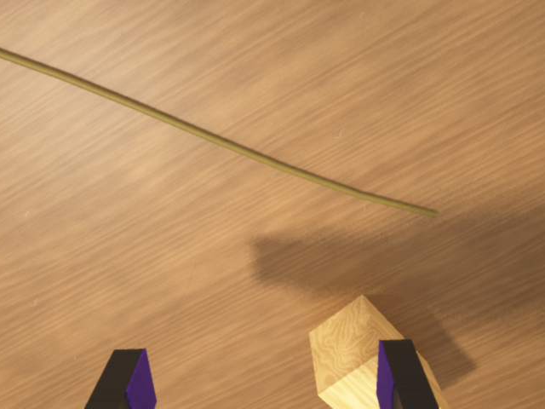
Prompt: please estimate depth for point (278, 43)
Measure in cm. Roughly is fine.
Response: 18 centimeters.

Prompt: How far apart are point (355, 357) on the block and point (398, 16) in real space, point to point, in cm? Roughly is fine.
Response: 15 centimeters.

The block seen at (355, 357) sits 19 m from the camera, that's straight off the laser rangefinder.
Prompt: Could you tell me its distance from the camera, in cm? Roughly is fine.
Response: That 19 m doesn't fit this picture. I'd estimate 19 centimeters.

